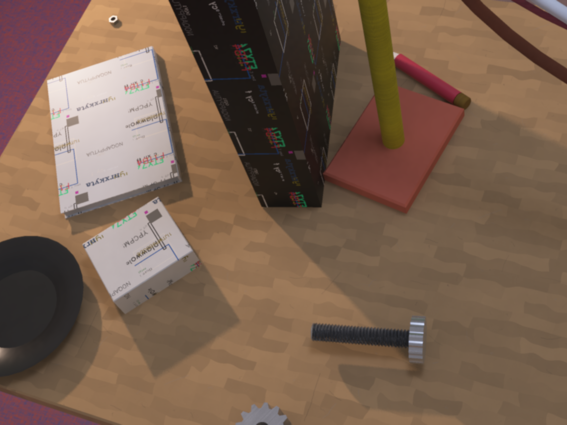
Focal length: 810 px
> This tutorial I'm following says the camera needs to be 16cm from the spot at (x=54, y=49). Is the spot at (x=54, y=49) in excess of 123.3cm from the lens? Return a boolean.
True
